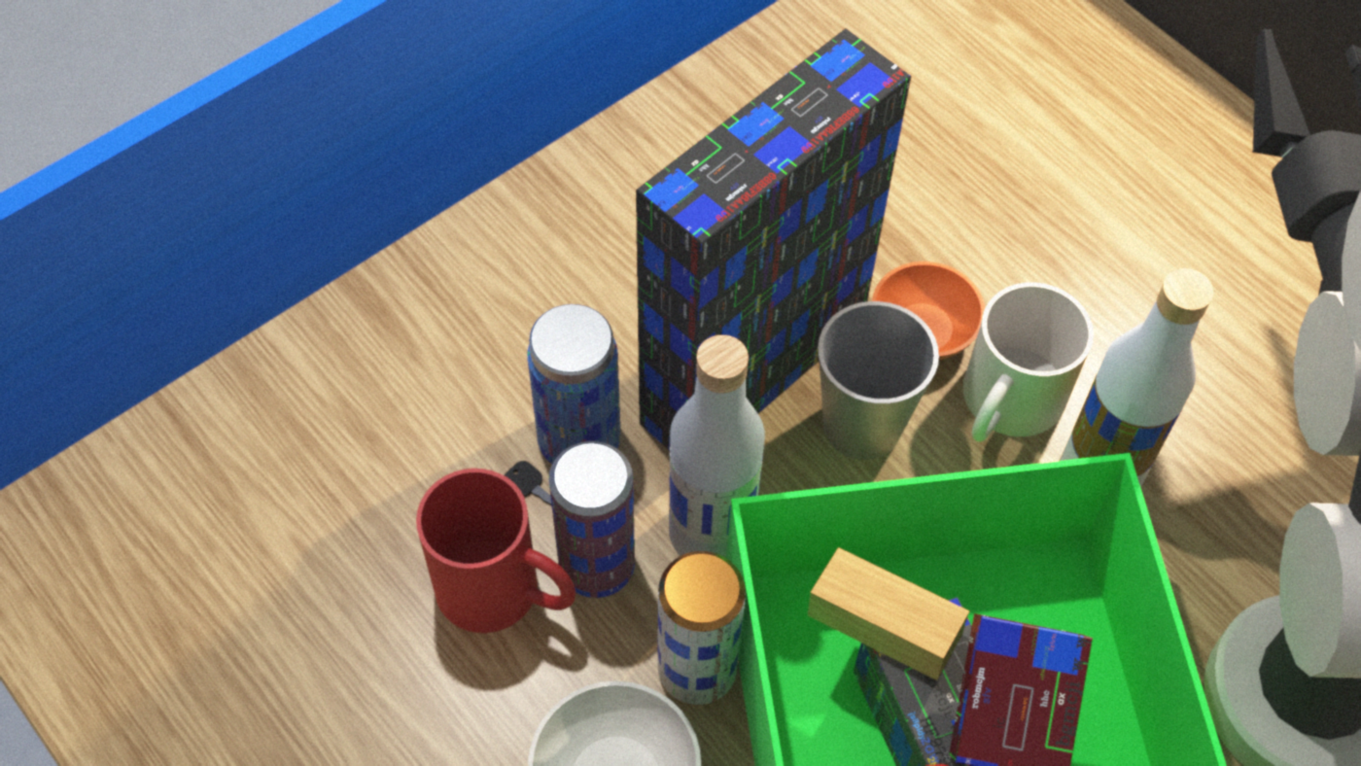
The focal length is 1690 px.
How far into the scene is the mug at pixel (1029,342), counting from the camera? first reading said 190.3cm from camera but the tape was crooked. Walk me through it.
True size ≈ 11.1 cm
Edges: (1005, 434), (1050, 286)
Size in the image = sqrt((1050 - 1005)^2 + (434 - 286)^2) = 155 px
Depth = focal length * true size / size in the image = 1690 * 11.1 / 155 = 121.0 cm
